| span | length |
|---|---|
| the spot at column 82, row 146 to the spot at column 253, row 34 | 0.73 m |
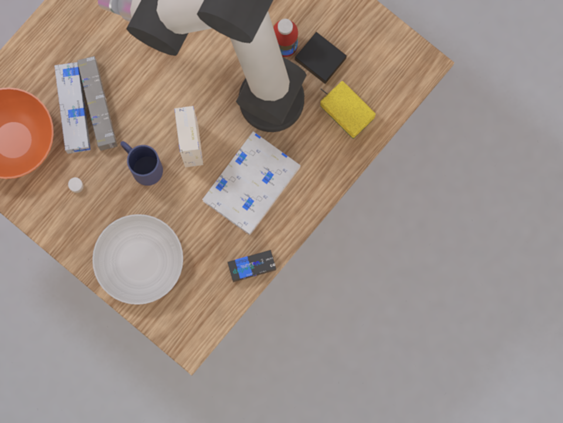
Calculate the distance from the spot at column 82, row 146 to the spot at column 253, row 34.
0.73 m
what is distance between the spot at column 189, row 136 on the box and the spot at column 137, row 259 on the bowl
0.3 m
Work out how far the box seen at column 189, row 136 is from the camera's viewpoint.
3.06 m
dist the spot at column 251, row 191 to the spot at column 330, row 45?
0.35 m
